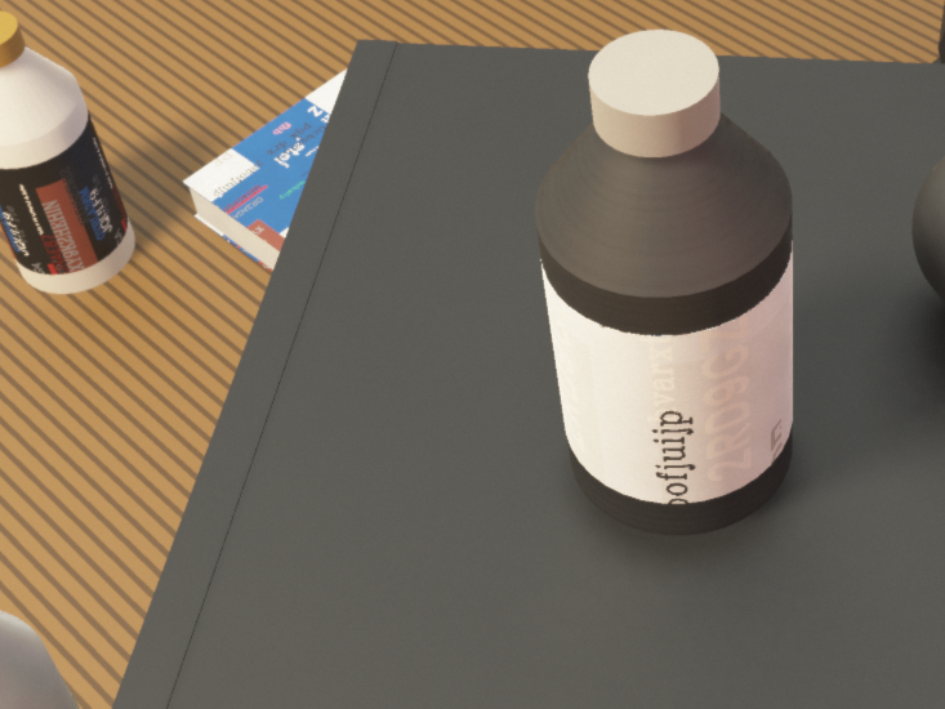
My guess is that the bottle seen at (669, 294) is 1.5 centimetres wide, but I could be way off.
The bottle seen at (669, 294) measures 6.1 centimetres across.
